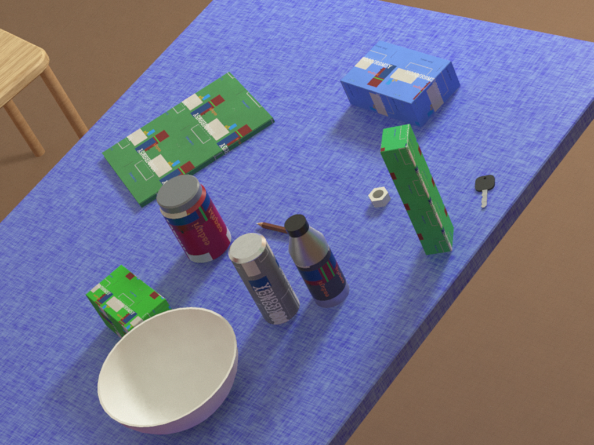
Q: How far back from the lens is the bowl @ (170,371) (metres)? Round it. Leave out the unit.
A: 2.1
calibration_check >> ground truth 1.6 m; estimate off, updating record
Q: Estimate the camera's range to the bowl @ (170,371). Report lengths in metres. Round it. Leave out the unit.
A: 1.6
